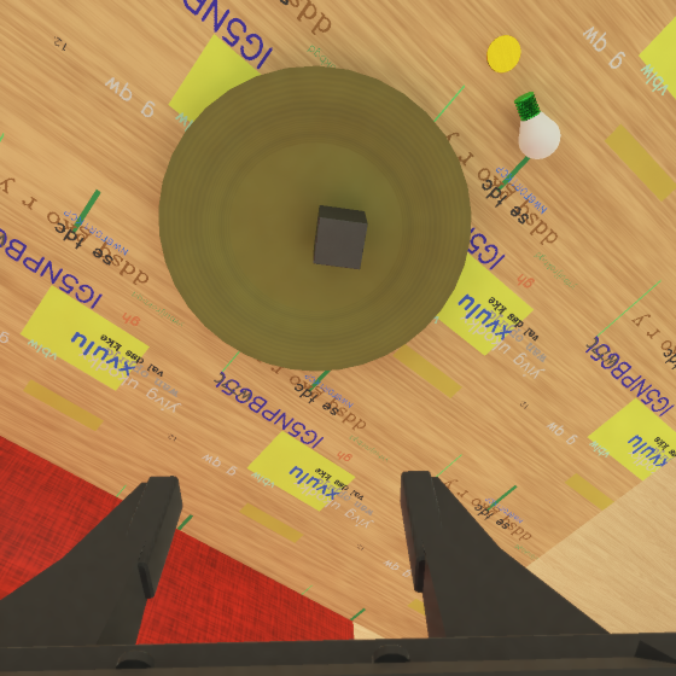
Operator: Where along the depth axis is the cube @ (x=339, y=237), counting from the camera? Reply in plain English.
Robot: The camera is 34 cm from the cube @ (x=339, y=237).
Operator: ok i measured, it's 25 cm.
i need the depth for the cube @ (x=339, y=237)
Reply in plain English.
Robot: The camera is 25 cm from the cube @ (x=339, y=237).
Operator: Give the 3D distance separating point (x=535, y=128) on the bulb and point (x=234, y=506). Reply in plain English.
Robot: Straight line: 26.7 cm.
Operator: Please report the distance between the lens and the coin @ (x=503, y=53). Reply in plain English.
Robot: The camera is 23.9 cm from the coin @ (x=503, y=53).
